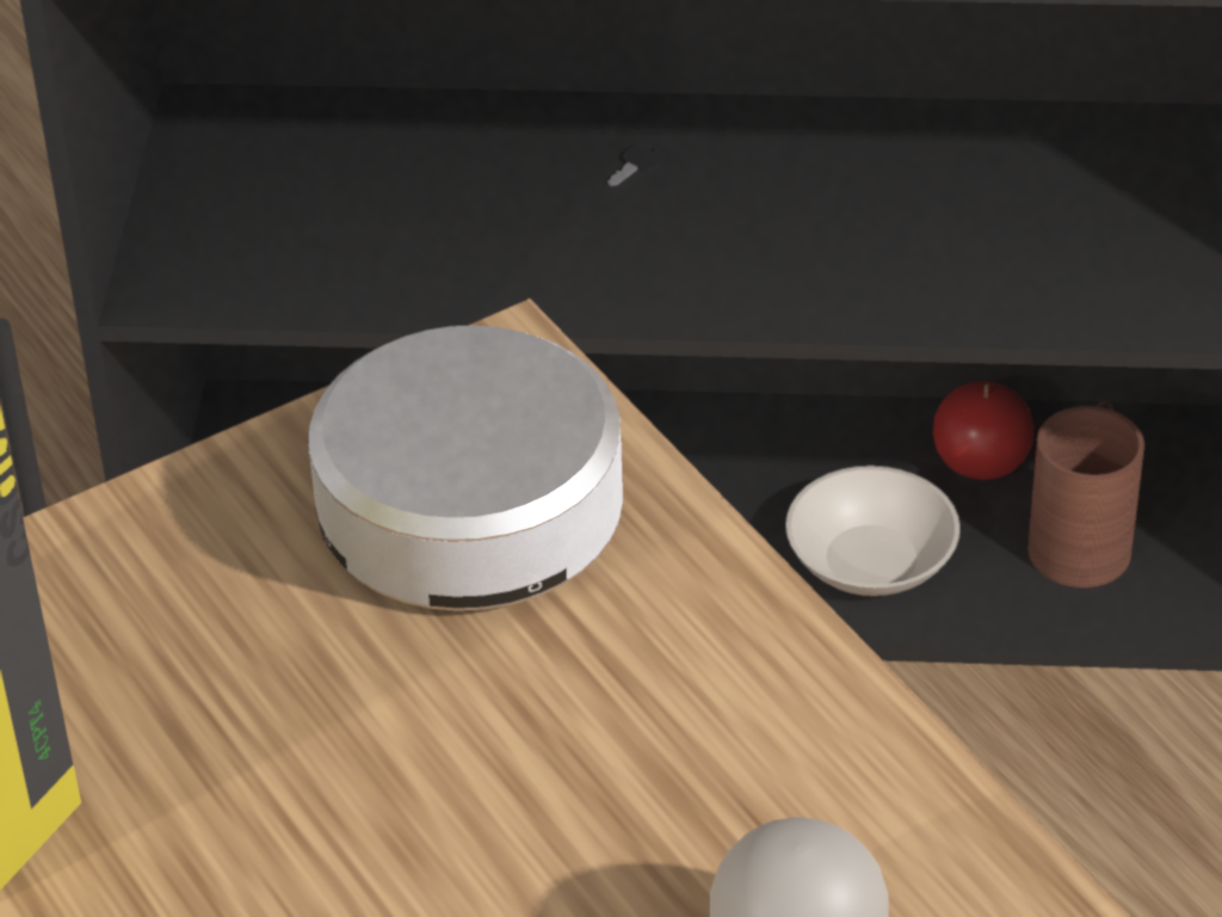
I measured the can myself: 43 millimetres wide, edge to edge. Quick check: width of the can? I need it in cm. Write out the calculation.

Physical size ≈ 4.3 cm (your figure)
Answer: 4.3 cm
